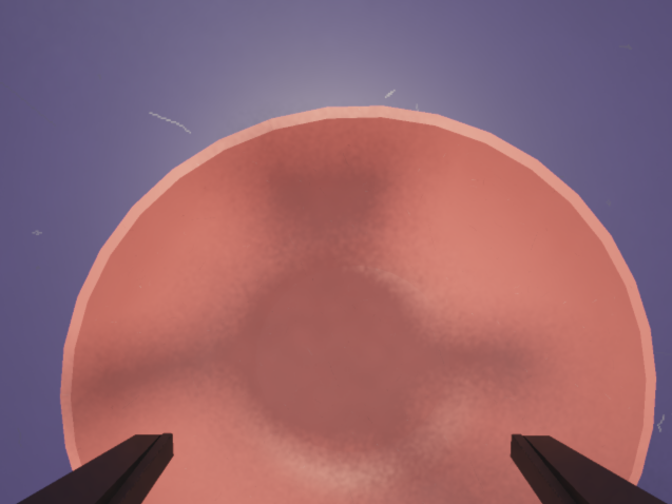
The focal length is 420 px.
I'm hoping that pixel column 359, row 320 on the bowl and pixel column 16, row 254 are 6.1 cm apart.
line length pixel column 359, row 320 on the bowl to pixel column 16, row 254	13.5 cm
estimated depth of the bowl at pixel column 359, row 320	16.3 cm
